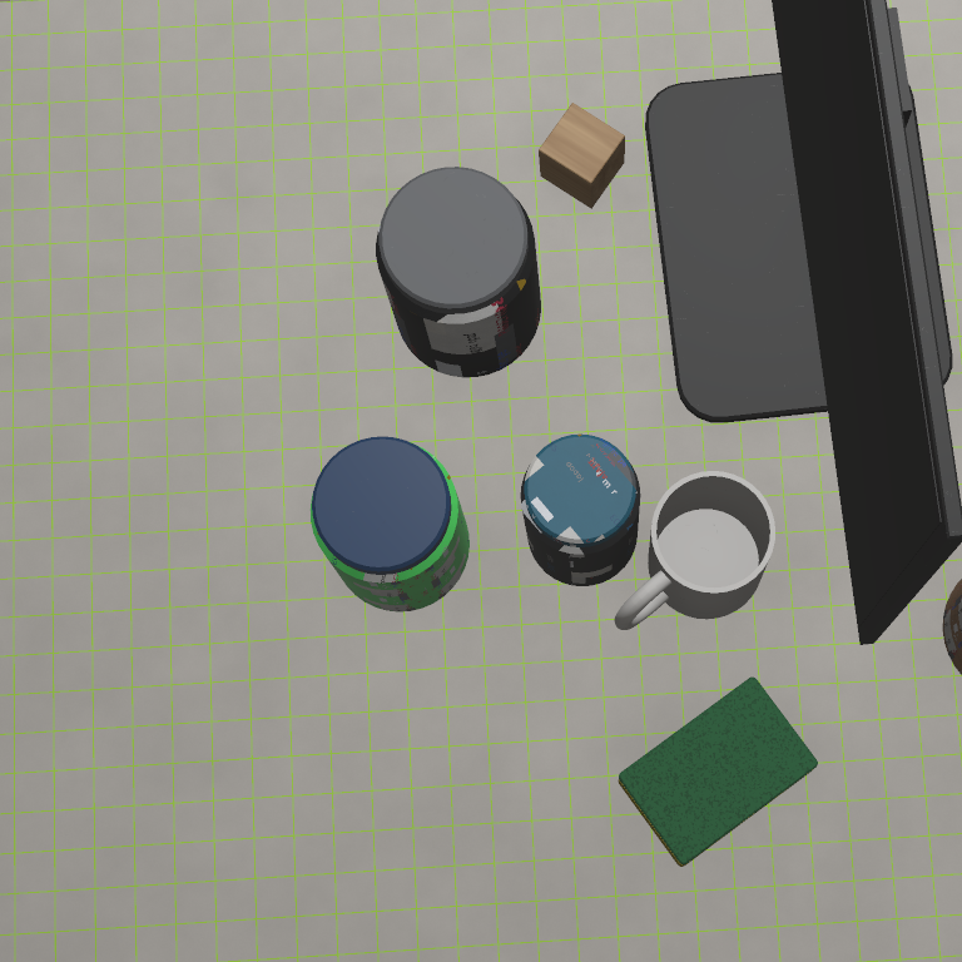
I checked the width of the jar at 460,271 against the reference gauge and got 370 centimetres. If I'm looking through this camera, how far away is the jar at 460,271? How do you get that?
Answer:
370 centimetres can't be right, so I'll go by the picture.
Actual span ≈ 8.6 cm
Endpoints: (384, 287), (536, 257)
Span in the image = sqrt((536 - 384)^2 + (287 - 257)^2) = 155 px
Focal length ≈ 2190 px
Depth = focal length * actual span / span in the image = 2190 * 8.6 / 155 = 121.5 cm
